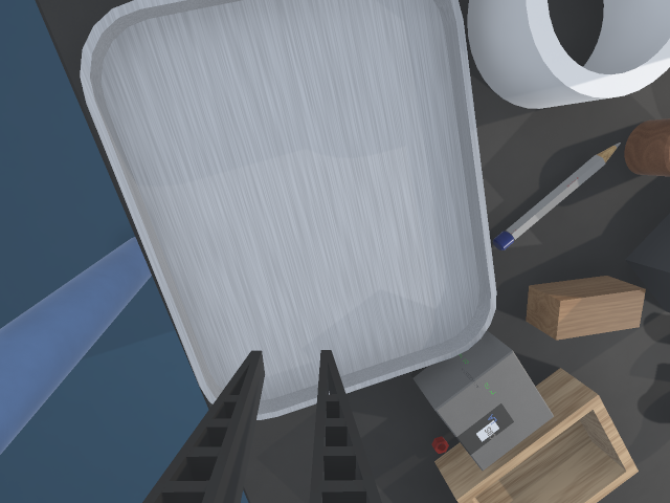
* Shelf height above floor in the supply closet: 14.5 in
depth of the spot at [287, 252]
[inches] It's about 8.6 in away.
